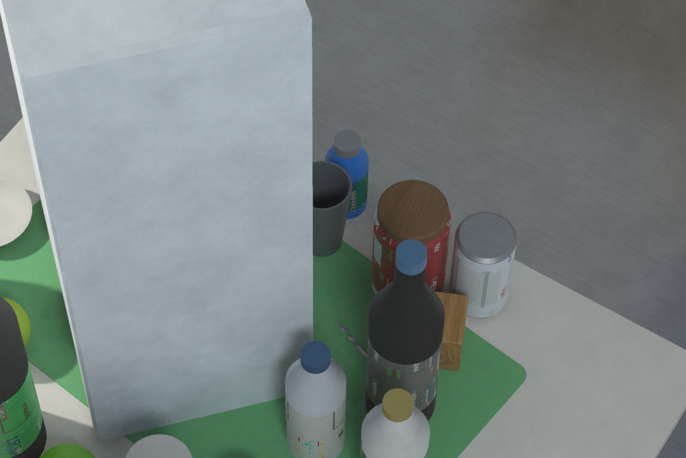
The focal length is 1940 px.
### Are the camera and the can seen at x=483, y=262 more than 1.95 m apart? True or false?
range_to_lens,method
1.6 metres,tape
false

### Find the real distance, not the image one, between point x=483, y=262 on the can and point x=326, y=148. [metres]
1.09 m

